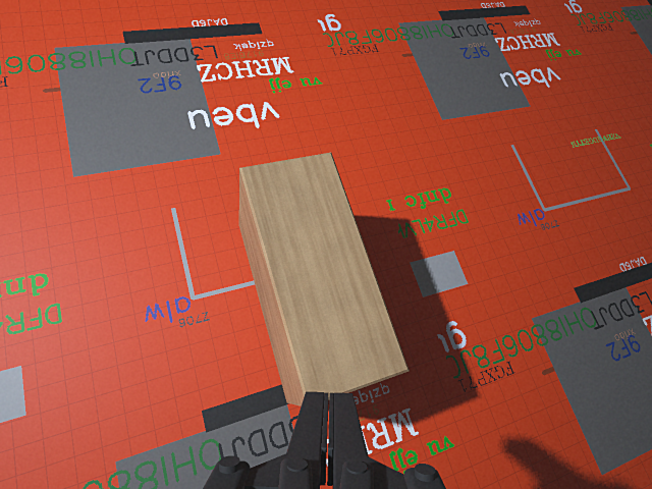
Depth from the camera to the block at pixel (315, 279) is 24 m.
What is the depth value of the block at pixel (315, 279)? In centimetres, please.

It looks closer to 24.3 cm, so I'd double-check that 24 m.

